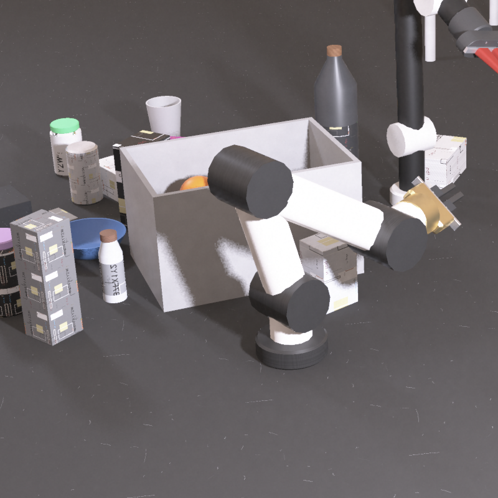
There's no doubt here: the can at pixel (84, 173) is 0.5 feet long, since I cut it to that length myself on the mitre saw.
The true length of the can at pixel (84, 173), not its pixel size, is 0.5 feet.
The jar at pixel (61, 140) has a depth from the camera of 11.2 feet.
